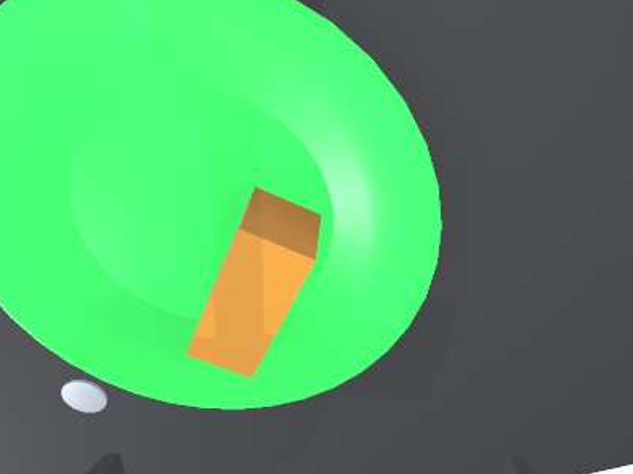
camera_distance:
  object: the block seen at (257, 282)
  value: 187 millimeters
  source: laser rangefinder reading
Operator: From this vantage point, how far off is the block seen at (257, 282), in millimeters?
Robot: 187 millimeters.
